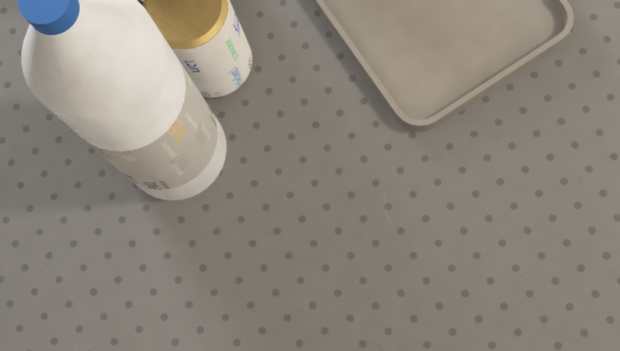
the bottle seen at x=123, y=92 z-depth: 61.1 cm
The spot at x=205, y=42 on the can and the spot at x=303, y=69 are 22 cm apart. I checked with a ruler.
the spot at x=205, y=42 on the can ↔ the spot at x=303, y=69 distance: 22 cm
